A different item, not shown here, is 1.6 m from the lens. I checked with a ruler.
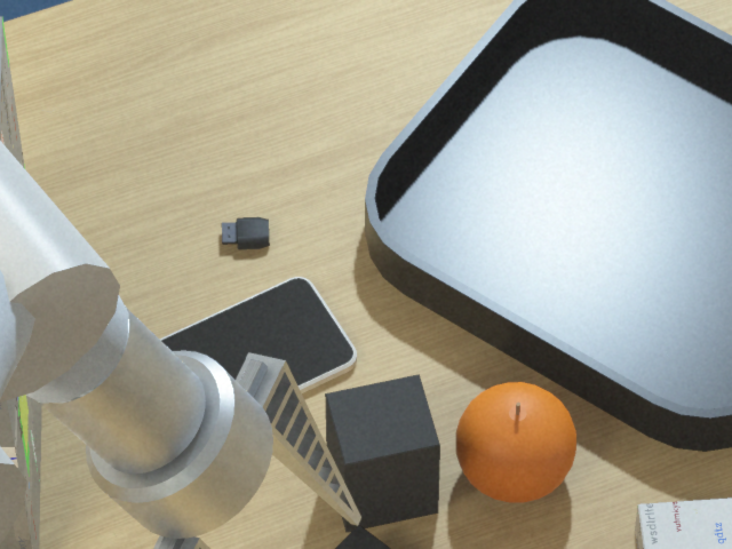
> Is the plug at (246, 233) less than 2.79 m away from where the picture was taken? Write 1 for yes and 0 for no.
1
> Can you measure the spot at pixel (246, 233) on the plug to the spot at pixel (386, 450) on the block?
0.22 m
